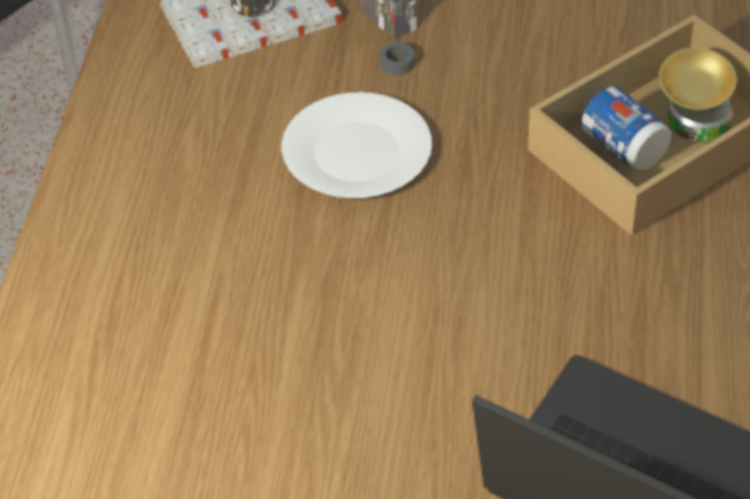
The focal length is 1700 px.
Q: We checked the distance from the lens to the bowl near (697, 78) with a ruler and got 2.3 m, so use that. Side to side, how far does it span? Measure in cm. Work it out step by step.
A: Distance from the camera = 230.0 cm (as stated)
Edges: (659, 78), (735, 78)
Apparent size = 735 − 659 = 76 px
Real size = distance from the camera × apparent size ÷ focal length = 230.0 × 76 ÷ 1700 = 10.3 cm
